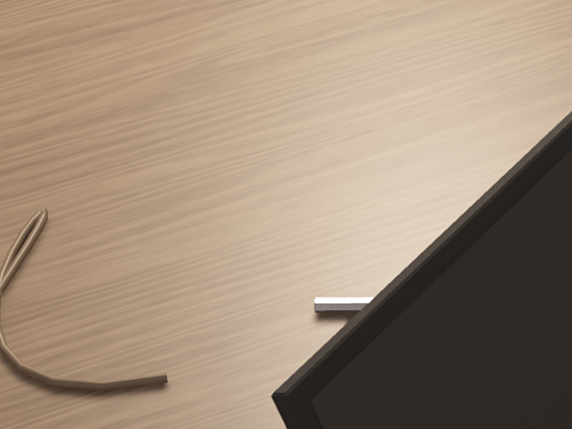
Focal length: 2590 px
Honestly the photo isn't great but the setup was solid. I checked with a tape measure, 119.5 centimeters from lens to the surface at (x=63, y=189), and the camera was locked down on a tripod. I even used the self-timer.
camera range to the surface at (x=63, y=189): 119.5 centimeters
